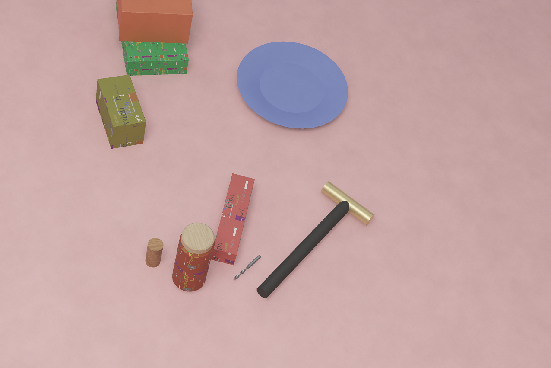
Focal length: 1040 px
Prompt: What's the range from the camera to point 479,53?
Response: 7.6 ft.

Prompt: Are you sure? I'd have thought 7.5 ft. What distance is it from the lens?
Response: 7.6 ft.

